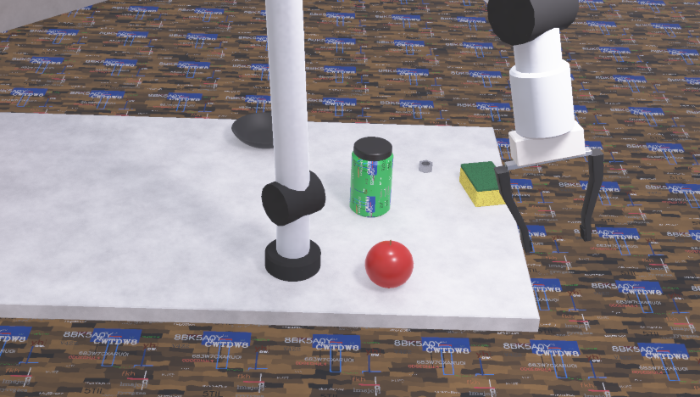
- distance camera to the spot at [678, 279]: 3.3 metres.
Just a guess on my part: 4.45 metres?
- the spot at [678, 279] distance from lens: 3.3 metres.
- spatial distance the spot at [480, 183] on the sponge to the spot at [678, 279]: 1.47 metres.
